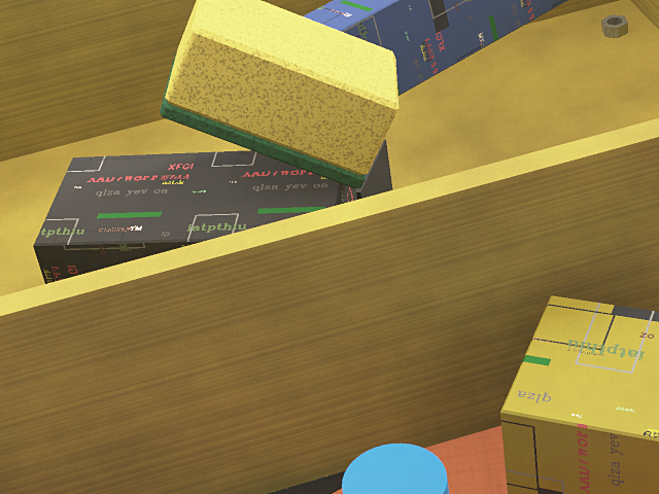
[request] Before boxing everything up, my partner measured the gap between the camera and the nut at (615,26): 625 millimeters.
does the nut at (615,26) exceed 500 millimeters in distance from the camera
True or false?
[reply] true
